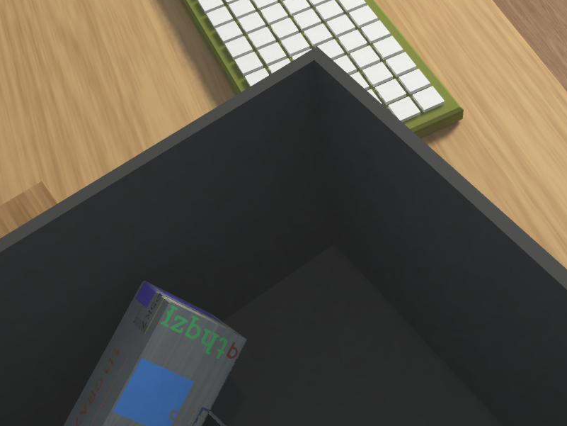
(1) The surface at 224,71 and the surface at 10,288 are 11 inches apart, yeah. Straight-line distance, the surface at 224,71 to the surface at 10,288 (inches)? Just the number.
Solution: 11
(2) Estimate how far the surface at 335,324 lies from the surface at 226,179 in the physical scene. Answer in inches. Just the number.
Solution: 5
